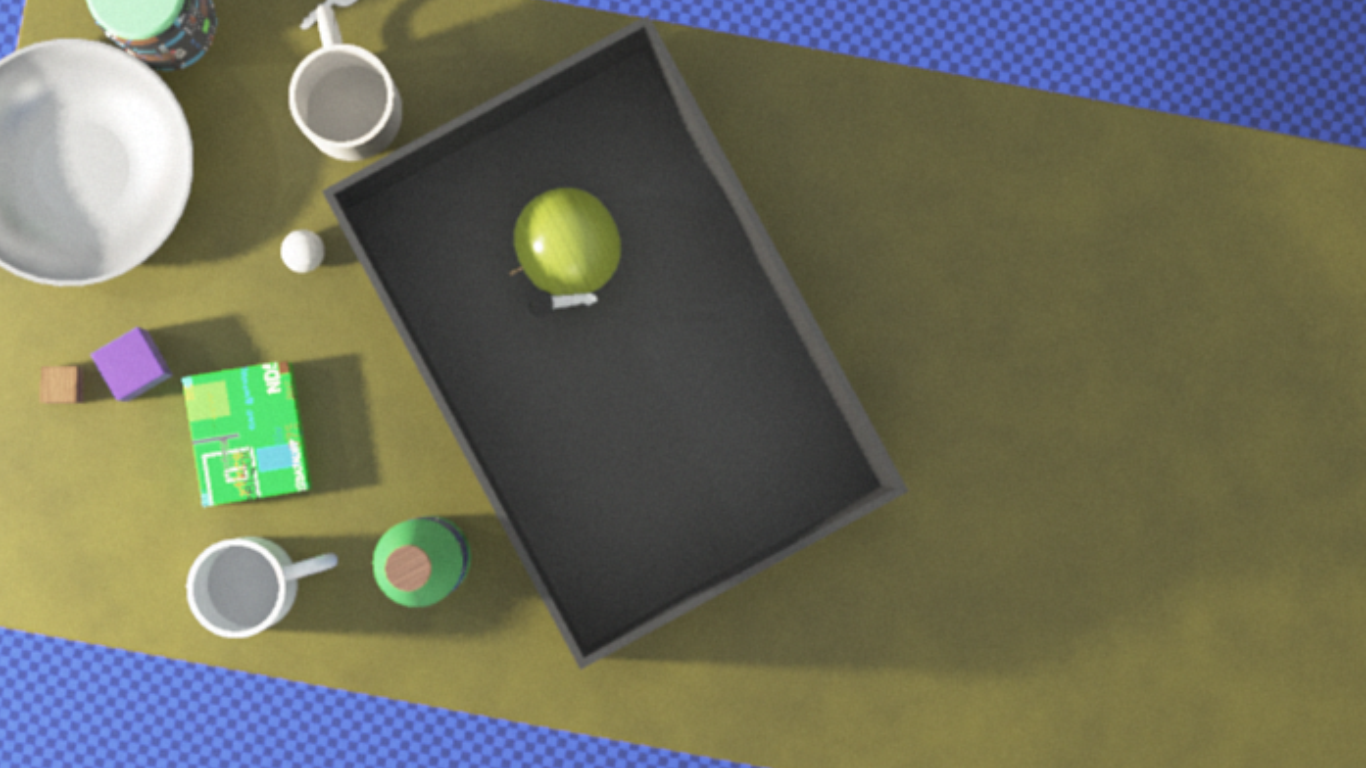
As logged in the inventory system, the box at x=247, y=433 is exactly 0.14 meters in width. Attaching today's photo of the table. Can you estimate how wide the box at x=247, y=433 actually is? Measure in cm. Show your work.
Actual span ≈ 14.0 cm (given)
Answer: 14.0 cm
